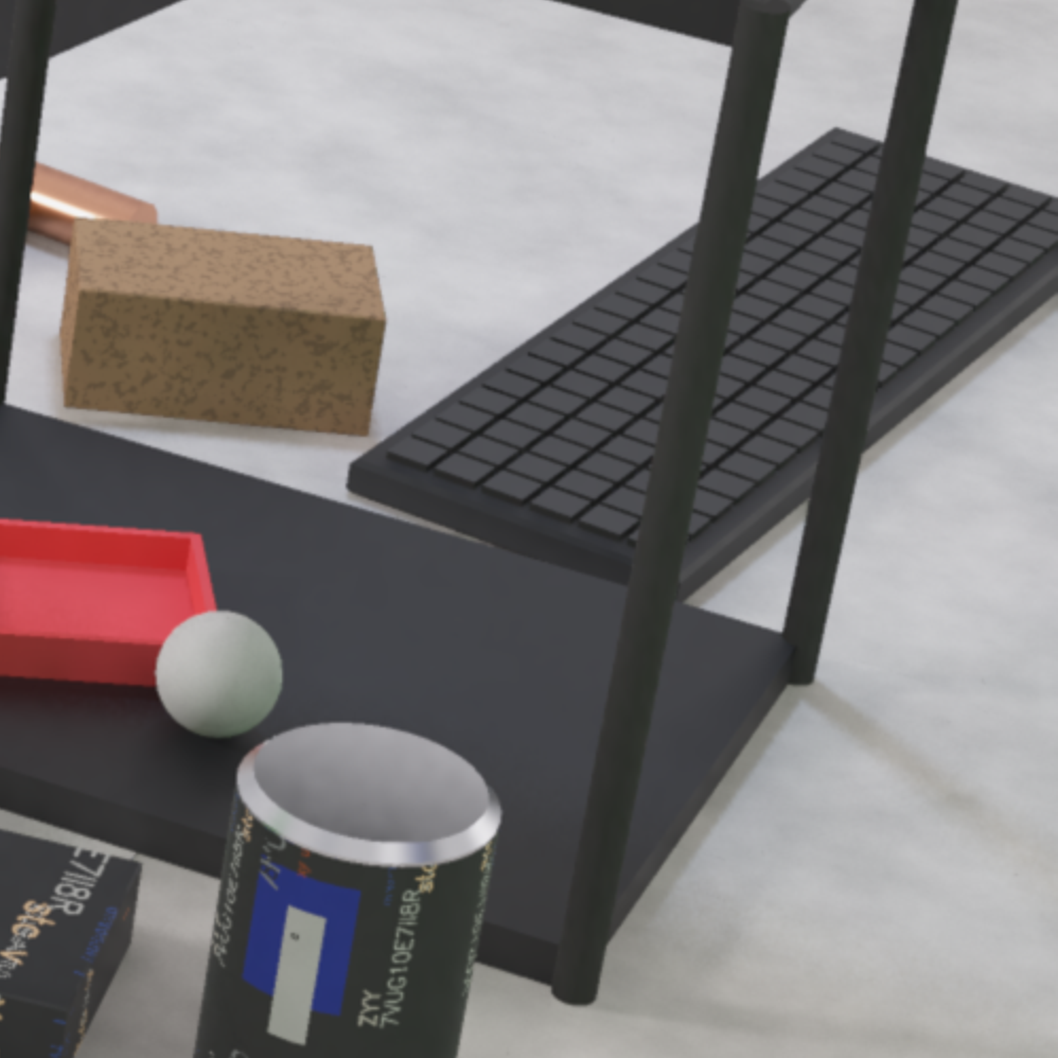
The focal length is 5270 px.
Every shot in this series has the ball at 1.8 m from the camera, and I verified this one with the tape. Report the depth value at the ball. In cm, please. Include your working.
Distance = 180.0 cm, as given
No estimate is needed, so the answer is 180.0 cm.
